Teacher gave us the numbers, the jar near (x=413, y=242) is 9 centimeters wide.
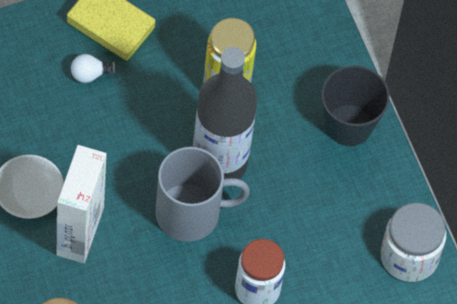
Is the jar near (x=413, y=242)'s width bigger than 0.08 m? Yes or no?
Yes.

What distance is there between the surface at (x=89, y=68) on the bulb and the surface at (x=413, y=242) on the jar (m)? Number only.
0.6

